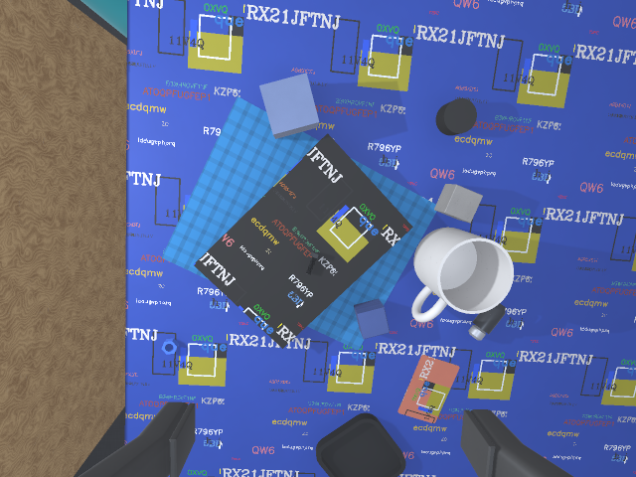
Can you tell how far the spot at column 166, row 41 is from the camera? about 0.404 meters
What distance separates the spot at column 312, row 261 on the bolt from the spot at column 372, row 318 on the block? about 0.096 meters
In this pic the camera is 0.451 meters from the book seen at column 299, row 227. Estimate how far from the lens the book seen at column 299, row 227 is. 0.451 meters
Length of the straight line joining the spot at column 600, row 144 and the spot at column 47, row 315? about 1.073 meters
